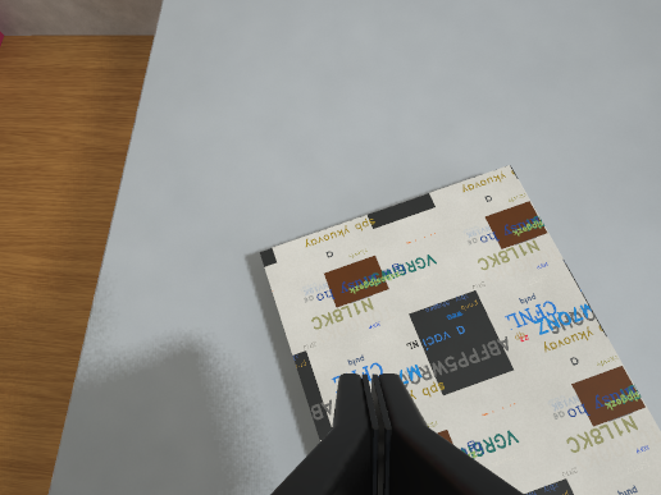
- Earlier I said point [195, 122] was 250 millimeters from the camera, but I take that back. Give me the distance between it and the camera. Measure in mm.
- about 253 millimeters
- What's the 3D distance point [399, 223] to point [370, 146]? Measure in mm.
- about 53 millimeters
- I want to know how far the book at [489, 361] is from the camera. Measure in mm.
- about 190 millimeters
